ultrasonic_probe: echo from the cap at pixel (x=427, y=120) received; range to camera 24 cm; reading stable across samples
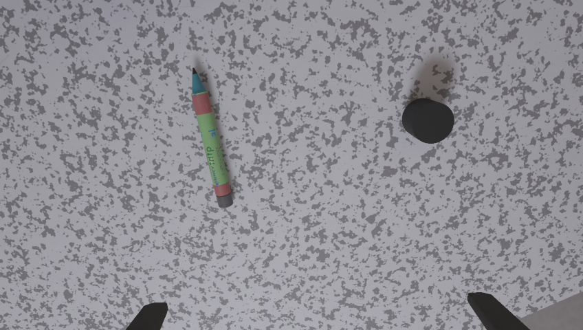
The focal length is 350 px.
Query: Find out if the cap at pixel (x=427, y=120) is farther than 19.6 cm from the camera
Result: Yes.
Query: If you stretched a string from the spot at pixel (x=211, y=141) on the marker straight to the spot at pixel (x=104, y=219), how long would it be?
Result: Approximately 11.8 cm.
